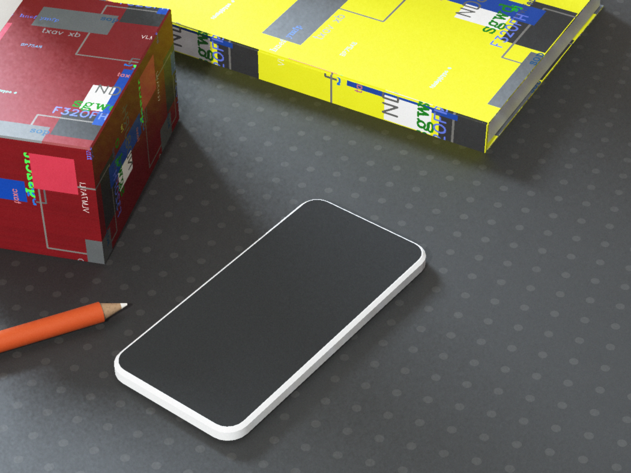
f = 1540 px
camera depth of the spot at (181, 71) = 870 mm.
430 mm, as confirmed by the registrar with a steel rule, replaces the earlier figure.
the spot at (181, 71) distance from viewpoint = 430 mm.
